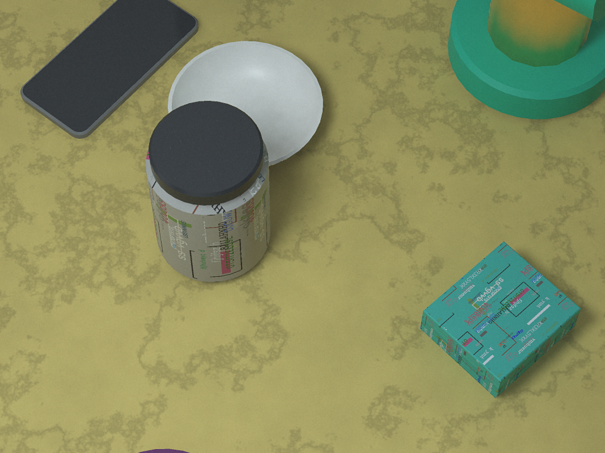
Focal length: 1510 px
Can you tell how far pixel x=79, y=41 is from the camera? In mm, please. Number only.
1226
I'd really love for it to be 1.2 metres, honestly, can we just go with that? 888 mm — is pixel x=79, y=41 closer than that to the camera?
No.
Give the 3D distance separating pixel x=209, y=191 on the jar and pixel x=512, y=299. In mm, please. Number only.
236
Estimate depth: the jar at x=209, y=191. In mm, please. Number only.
1020
